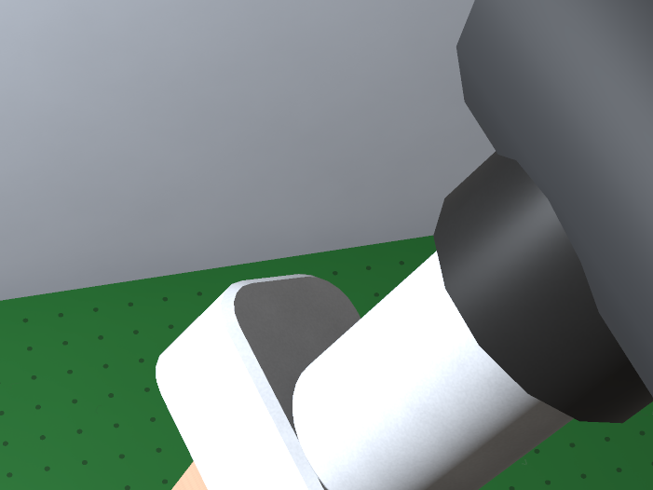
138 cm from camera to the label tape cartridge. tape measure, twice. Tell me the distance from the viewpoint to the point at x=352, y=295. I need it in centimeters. 106
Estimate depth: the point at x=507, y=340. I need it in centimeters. 43.1
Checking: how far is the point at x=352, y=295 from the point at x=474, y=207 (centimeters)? 62.2
